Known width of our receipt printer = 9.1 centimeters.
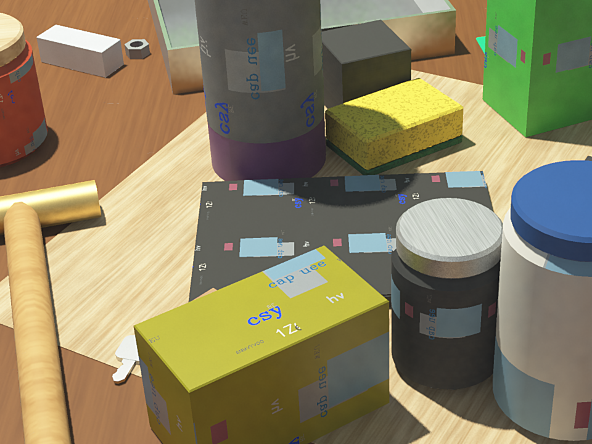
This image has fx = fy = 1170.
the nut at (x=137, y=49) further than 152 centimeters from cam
no
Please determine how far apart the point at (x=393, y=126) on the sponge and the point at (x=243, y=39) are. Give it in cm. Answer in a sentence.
A straight line from the point at (x=393, y=126) on the sponge to the point at (x=243, y=39) would be 13.9 centimeters long.
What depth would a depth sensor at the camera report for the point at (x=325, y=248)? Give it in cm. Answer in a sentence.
Measured from the camera, the point at (x=325, y=248) is 67.3 centimeters away.
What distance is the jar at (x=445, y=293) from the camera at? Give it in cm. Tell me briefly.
The depth of the jar at (x=445, y=293) is 63.5 centimeters.
